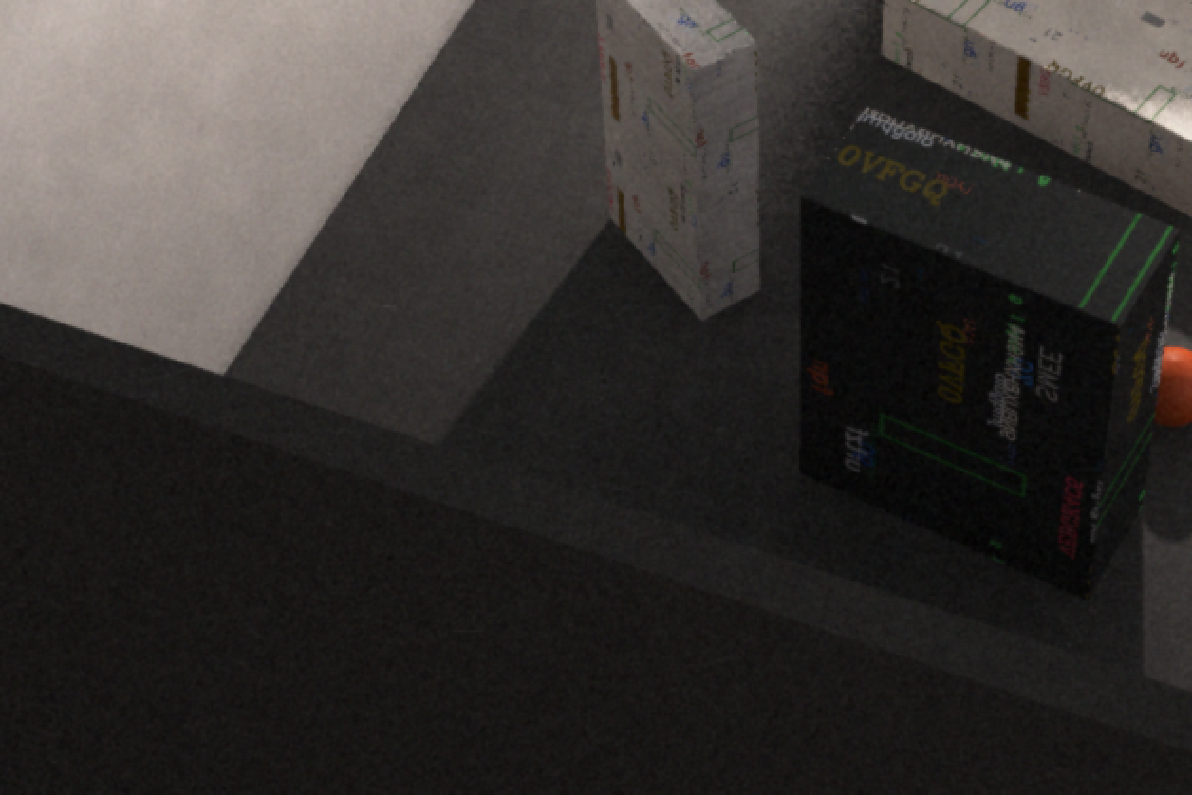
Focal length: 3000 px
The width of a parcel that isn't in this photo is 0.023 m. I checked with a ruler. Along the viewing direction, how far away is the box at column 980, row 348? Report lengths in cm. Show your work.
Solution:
Actual size ≈ 17.8 cm
Opposite edges: (799, 285), (1153, 422)
Size in the image = √((1153 − 799)² + (422 − 285)²) = 380 px
Depth = focal length × actual size ÷ size in the image = 3000 × 17.8 ÷ 380 = 140.5 cm
